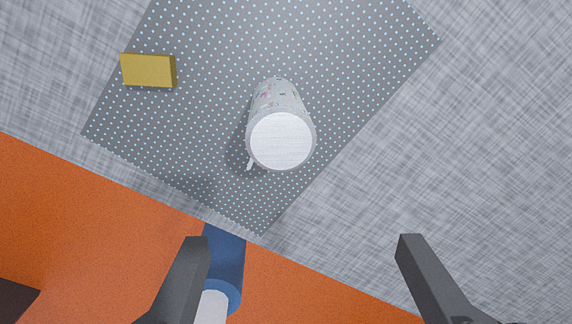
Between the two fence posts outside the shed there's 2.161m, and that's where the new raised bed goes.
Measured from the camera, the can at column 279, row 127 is 0.199m away.
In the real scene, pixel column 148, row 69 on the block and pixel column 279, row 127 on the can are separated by 0.172m, point to point.
